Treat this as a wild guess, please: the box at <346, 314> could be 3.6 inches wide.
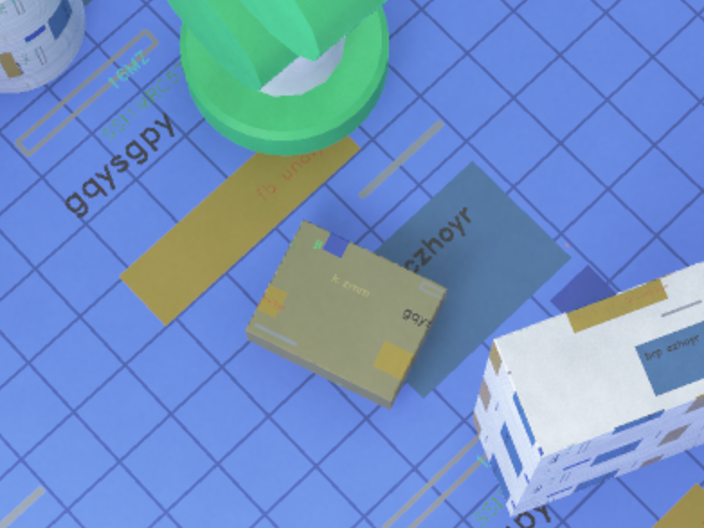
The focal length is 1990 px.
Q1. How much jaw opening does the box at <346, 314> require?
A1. Approx. 3.4 inches

